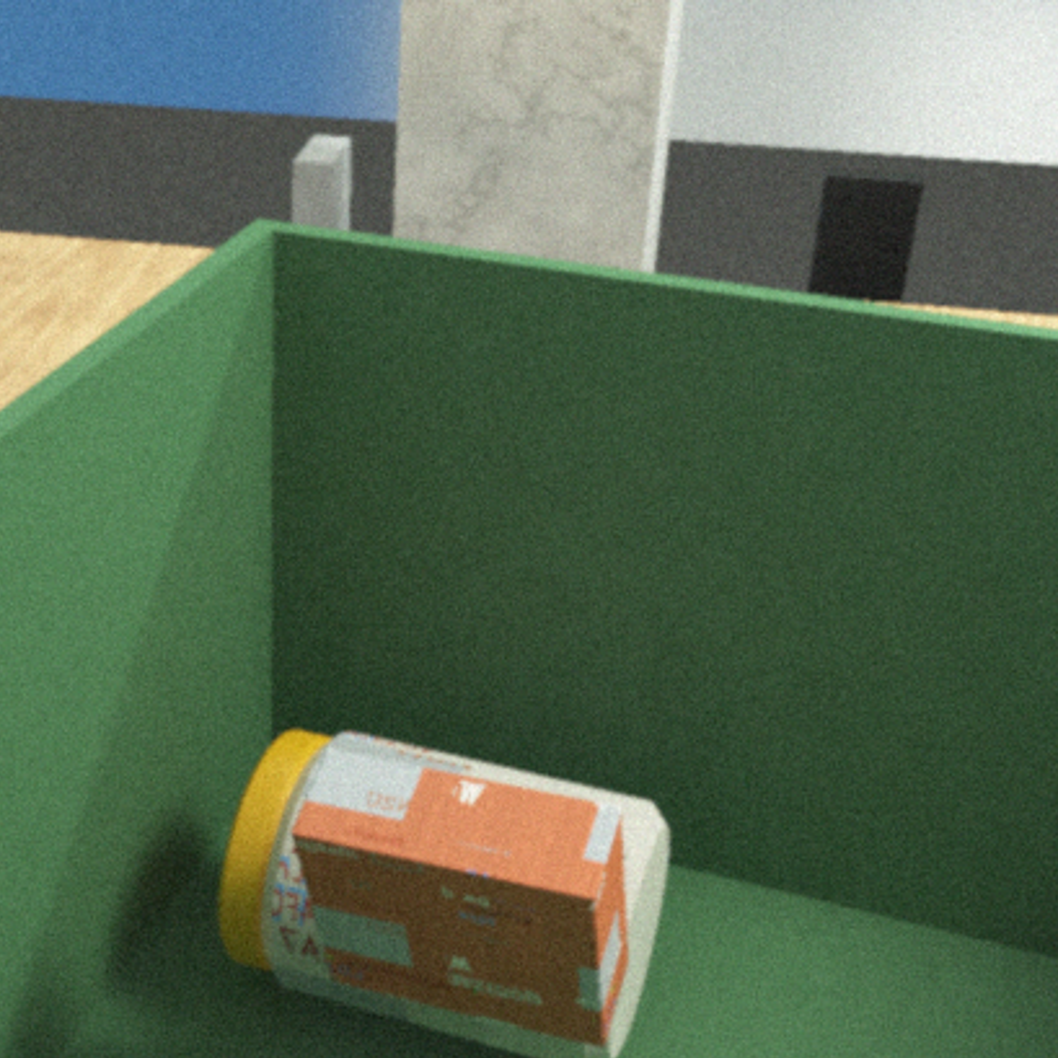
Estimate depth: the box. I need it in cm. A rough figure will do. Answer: 47 cm
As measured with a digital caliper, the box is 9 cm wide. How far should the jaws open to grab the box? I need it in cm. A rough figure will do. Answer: 9 cm
